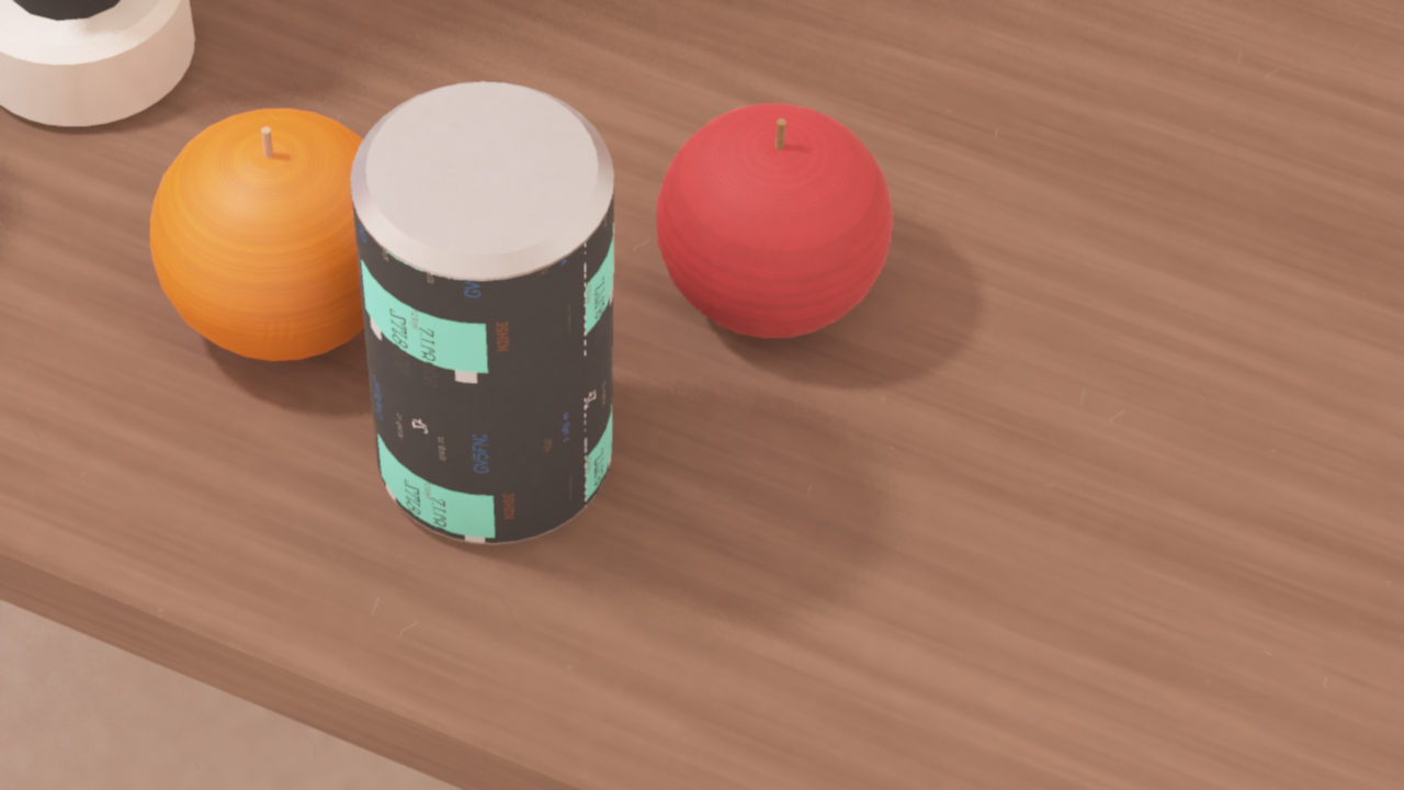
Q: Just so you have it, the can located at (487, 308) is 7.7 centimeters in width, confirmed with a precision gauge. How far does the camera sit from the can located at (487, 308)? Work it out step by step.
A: Physical size ≈ 7.7 cm (as stated)
Edge pixels: (363, 313), (612, 313)
Apparent size = 612 − 363 = 249 px
Focal length ≈ 2950 px
Distance = focal length × physical size / apparent size = 2950 × 7.7 / 249 = 91.2 cm
